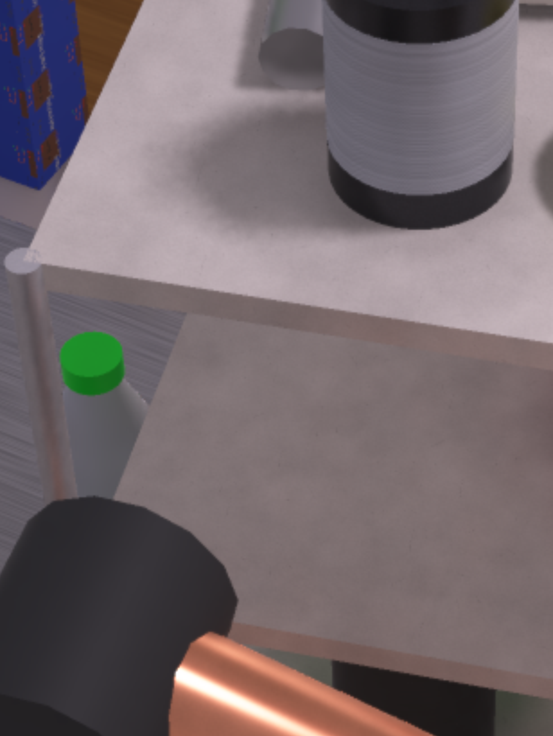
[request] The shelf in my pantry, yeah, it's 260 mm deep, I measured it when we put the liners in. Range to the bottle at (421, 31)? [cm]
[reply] 77.2 cm from the camera.
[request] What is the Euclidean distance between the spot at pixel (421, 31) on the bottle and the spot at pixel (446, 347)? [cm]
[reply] 9.9 cm
